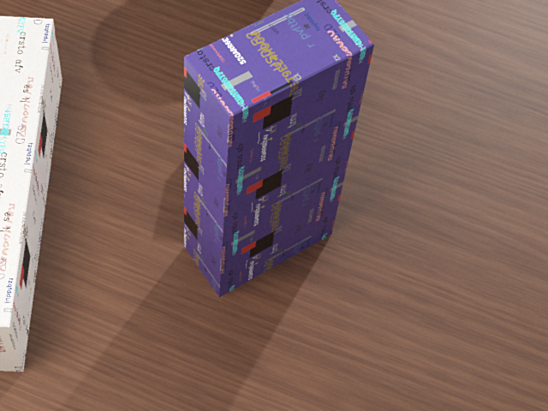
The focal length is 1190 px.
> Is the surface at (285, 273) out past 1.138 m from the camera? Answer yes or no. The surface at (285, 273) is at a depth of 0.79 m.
No.
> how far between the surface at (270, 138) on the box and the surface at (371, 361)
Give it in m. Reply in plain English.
0.194 m
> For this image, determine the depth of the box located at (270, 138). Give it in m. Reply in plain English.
The depth is 0.64 m.
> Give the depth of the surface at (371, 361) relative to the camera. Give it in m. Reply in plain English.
0.762 m from the camera.
